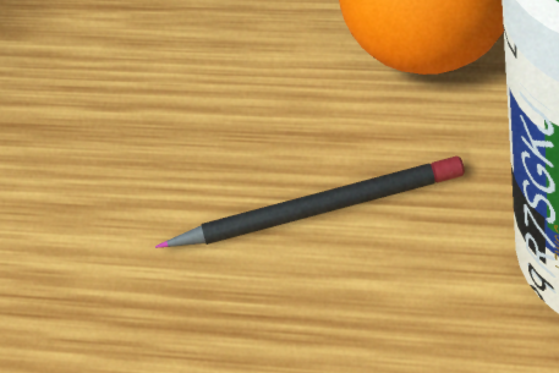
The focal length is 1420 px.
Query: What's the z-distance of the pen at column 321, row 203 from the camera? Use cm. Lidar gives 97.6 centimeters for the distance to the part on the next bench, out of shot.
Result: Roughly 52.8 centimeters.
